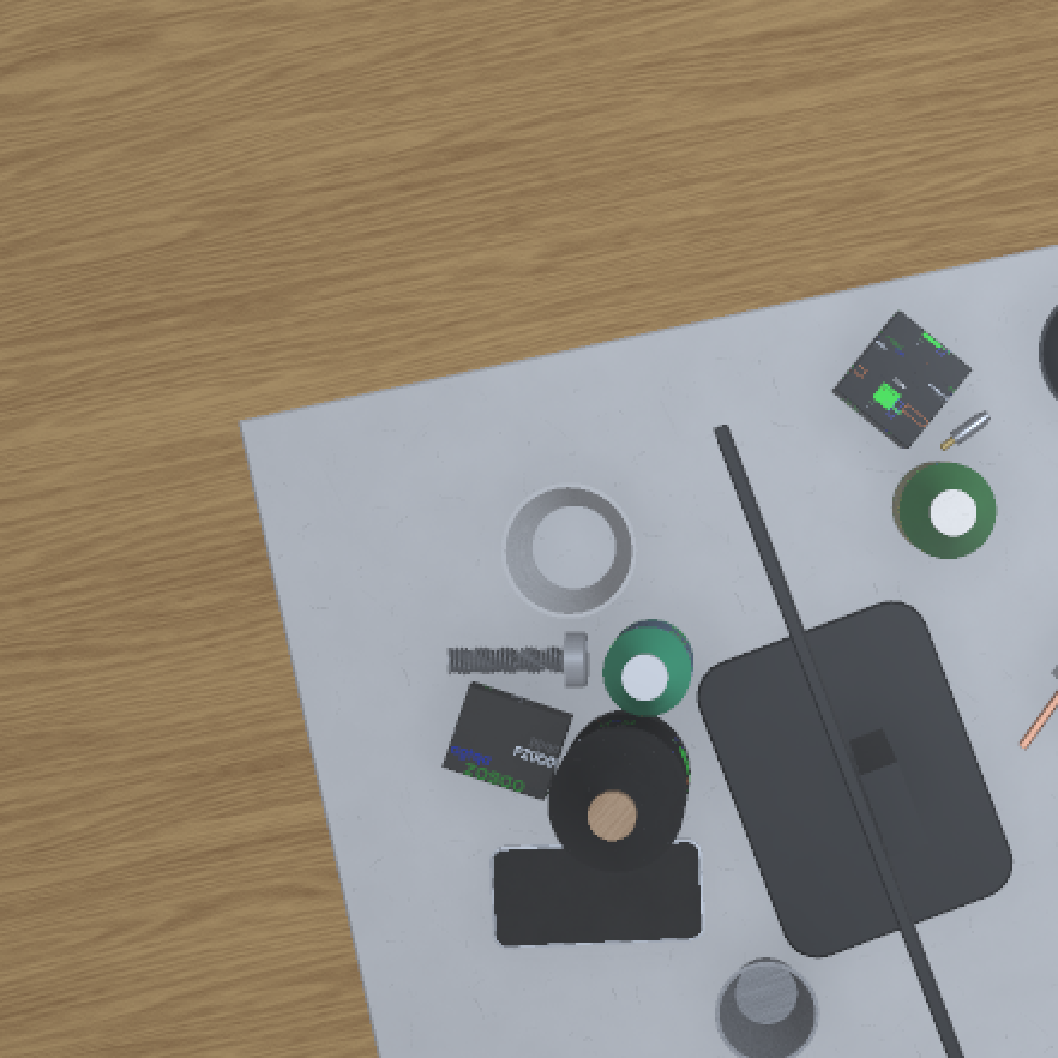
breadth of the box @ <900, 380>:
0.06 meters.
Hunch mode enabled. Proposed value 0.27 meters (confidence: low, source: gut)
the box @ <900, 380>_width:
0.06 meters.
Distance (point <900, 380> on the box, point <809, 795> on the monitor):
0.32 meters.
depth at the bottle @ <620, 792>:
2.33 meters.
